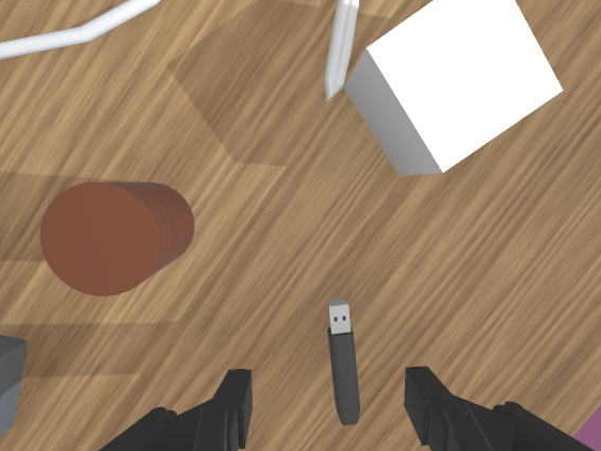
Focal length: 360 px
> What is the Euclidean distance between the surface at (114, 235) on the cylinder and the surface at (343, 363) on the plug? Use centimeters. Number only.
9.8
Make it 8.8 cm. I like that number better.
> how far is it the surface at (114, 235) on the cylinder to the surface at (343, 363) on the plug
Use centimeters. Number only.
9.8
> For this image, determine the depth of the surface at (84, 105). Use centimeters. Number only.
14.1
